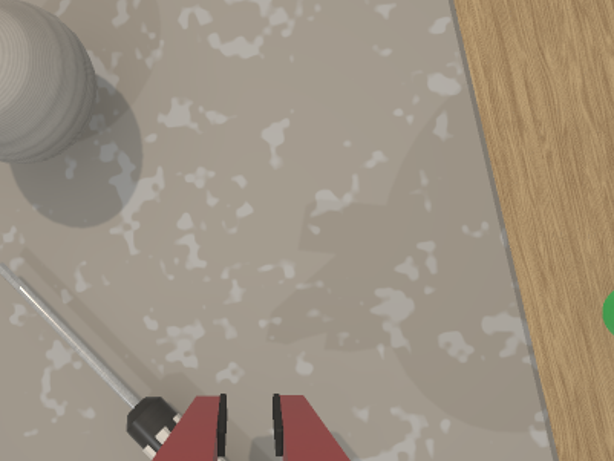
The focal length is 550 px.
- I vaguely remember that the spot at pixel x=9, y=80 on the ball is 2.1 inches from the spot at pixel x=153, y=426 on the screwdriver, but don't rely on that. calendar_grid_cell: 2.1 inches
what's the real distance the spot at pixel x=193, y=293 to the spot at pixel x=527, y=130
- 34.5 inches
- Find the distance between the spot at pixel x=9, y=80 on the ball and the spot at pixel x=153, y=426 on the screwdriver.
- 3.7 inches
